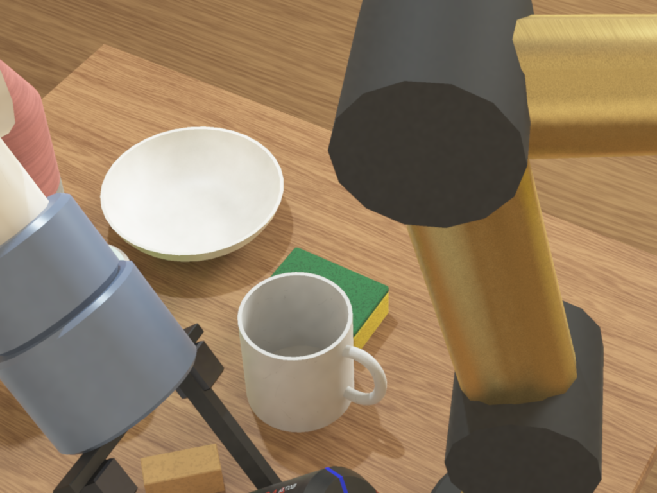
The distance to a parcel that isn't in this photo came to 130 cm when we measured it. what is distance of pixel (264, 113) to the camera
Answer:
135.7 cm
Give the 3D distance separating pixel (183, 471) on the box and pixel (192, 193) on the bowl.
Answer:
33.8 cm
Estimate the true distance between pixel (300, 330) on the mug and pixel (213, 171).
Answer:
23.2 cm
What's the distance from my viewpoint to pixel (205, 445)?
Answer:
104 cm
